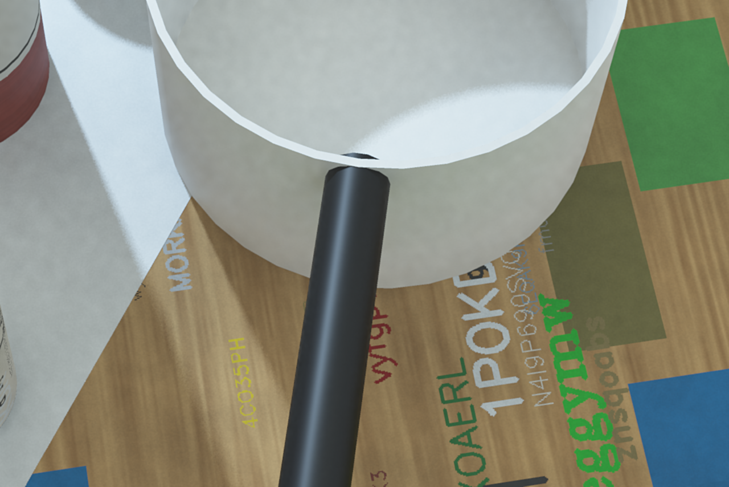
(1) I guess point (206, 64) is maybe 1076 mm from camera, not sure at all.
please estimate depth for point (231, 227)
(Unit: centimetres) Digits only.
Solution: 88.1
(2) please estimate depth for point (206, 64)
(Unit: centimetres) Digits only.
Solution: 91.7
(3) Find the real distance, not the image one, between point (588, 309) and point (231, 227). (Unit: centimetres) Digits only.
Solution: 13.4
